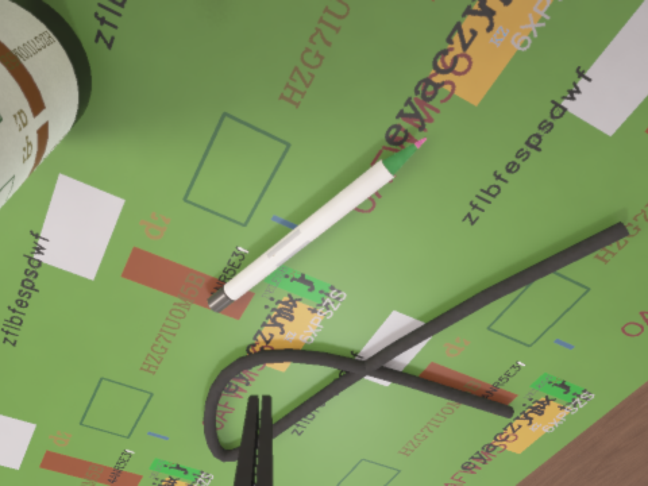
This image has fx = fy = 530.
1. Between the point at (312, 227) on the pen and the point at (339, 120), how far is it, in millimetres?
42 mm
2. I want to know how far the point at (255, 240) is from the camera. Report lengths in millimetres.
218 mm
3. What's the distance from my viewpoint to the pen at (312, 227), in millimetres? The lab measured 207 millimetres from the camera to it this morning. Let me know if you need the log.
207 mm
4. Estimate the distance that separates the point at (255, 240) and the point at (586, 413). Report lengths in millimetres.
209 mm
